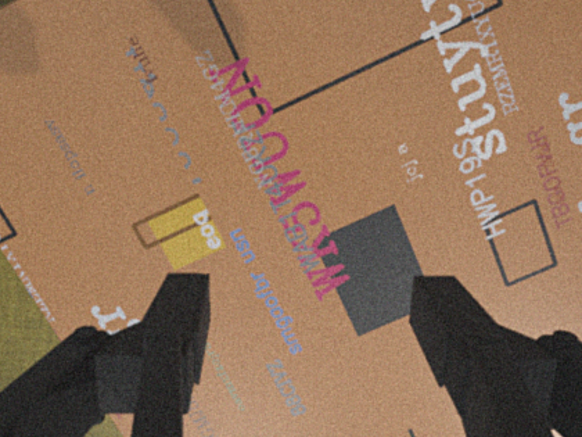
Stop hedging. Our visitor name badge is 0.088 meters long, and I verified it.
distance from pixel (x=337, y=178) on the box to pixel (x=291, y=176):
0.016 meters
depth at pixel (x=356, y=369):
0.229 meters
